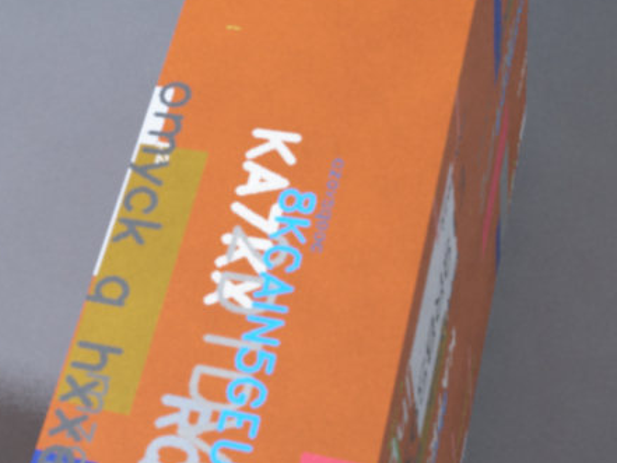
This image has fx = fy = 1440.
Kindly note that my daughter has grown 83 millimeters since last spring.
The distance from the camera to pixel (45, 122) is 467 millimeters.
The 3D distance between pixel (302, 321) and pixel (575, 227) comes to 226 millimeters.
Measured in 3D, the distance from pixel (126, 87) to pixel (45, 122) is 30 millimeters.
